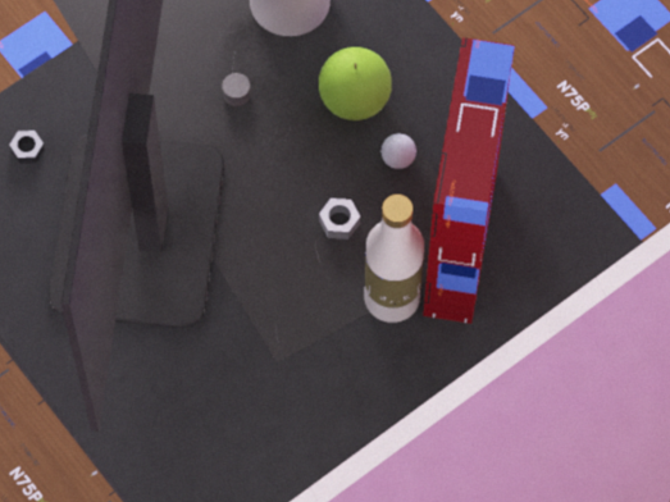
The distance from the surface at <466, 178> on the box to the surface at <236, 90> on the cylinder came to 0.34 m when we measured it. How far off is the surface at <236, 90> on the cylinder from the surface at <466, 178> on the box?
0.34 m
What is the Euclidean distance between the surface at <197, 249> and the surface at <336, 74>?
0.19 m
